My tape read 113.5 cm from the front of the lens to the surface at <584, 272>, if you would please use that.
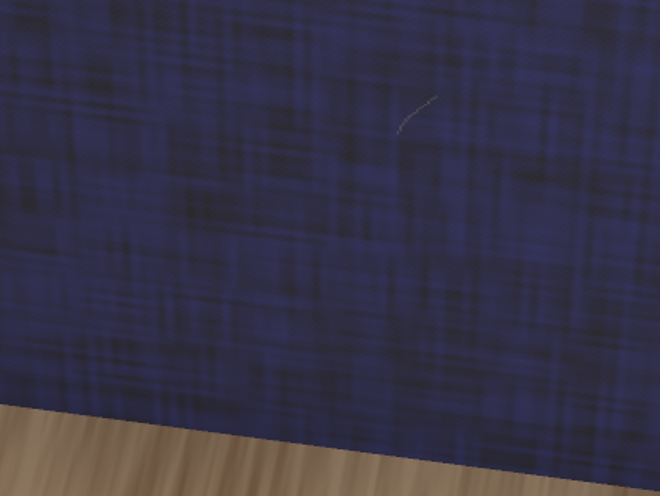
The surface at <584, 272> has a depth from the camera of 113.5 cm.
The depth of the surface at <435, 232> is 113.3 cm.
